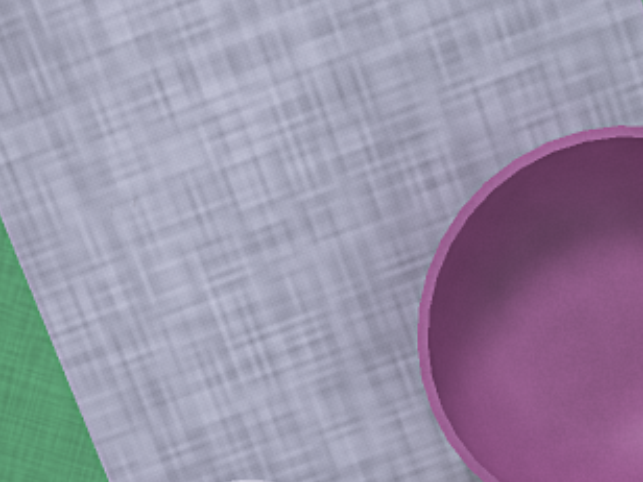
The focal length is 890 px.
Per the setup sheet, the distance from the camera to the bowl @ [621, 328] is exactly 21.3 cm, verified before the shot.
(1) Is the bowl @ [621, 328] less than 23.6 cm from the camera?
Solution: Yes
